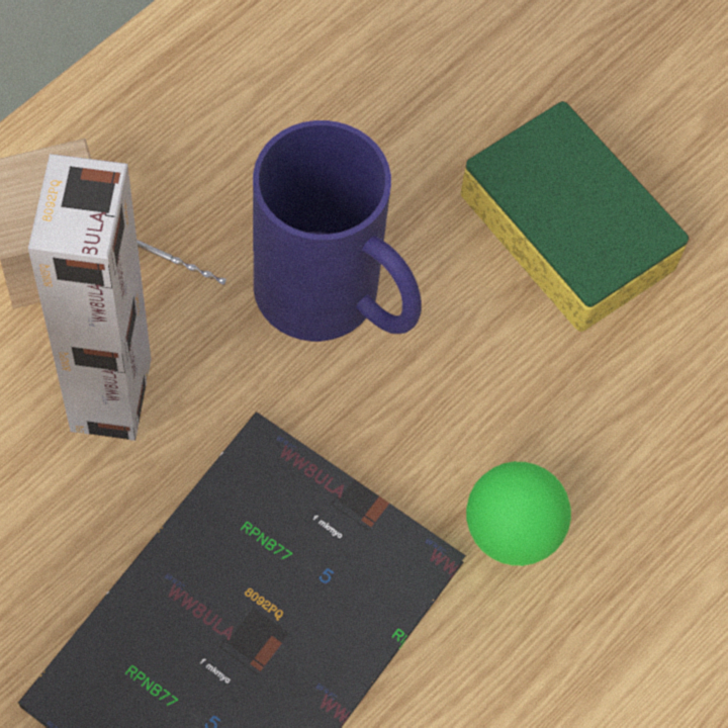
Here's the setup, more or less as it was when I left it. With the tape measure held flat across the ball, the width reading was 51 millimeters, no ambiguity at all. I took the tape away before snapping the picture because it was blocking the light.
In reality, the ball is 51 millimeters wide.
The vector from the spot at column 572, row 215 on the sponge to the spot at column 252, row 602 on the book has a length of 270 millimeters.
